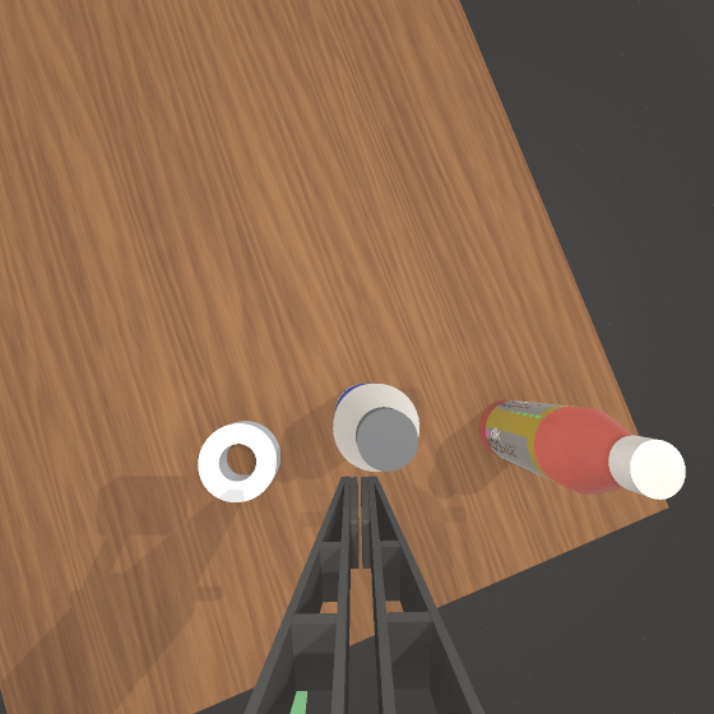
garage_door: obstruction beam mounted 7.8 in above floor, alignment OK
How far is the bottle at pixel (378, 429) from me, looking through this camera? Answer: Close to 6.1 in.
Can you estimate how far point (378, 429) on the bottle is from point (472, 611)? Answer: About 53.3 in.
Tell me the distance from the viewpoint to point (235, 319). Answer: Roughly 12 in.
